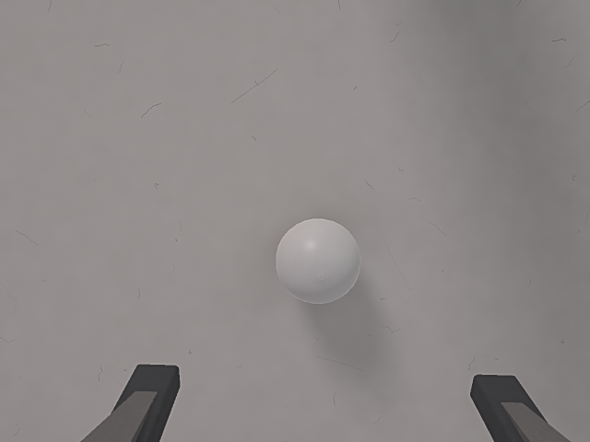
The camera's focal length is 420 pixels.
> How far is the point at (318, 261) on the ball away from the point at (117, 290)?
In the real scene, the point at (318, 261) on the ball and the point at (117, 290) are separated by 12.1cm, point to point.
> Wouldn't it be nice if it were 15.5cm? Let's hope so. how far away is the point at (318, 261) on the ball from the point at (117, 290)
Between the point at (318, 261) on the ball and the point at (117, 290), the distance is 12.1cm.
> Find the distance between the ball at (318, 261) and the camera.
In camera coordinates, the ball at (318, 261) has a depth of 19.1cm.
